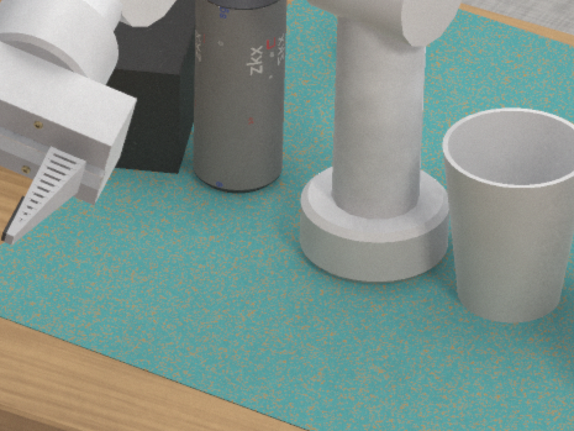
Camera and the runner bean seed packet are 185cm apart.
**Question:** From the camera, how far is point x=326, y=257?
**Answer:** 334cm

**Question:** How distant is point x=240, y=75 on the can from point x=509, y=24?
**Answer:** 28cm

